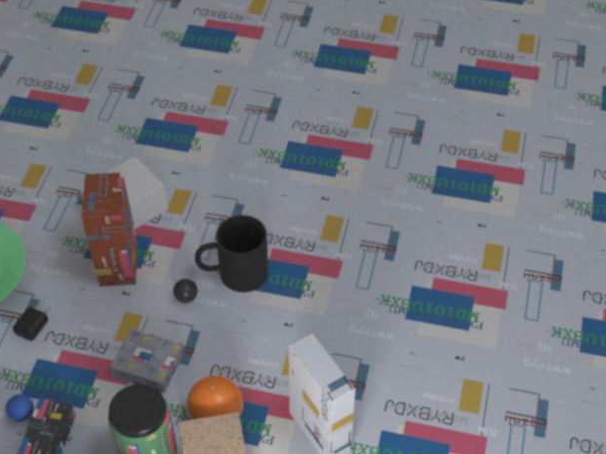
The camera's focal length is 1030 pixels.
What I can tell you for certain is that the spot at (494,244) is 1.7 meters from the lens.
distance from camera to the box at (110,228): 1.54 meters
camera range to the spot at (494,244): 1.7 meters
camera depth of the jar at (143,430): 1.33 meters
